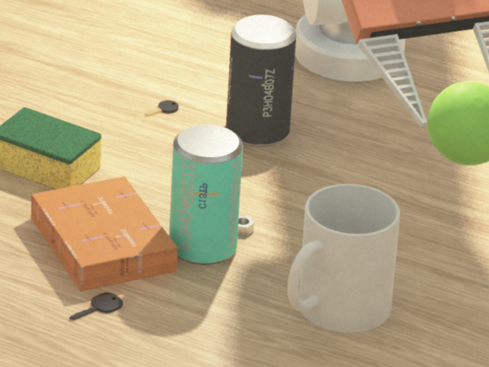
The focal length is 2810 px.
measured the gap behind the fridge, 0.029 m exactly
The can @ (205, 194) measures 0.06 m across.
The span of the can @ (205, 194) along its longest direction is 0.13 m.
